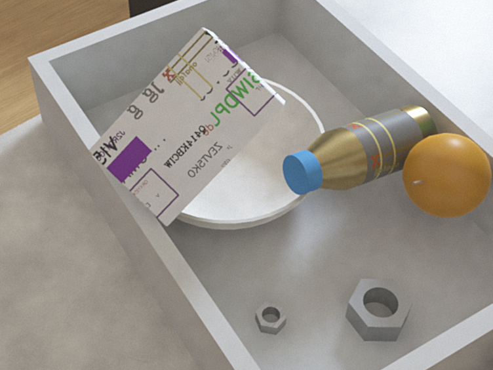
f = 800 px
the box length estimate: 11.6 cm
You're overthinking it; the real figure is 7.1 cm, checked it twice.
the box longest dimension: 7.1 cm
